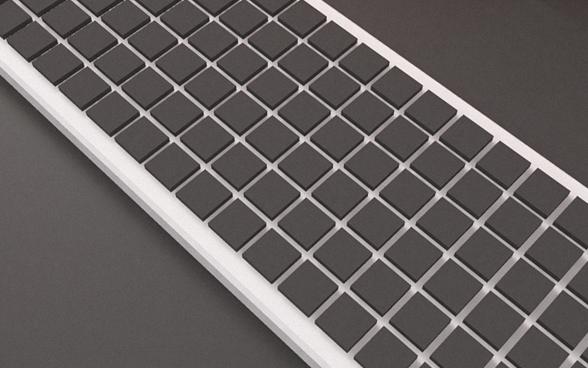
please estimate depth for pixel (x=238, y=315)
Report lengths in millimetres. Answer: 304 millimeters.
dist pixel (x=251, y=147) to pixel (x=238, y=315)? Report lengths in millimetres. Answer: 70 millimeters.
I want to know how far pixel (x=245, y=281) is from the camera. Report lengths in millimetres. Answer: 296 millimeters.
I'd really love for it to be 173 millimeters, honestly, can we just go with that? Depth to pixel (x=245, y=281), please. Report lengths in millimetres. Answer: 296 millimeters.
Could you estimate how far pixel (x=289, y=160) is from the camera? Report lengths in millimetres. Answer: 321 millimeters.
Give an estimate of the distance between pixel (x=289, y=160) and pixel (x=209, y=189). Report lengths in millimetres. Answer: 35 millimeters.
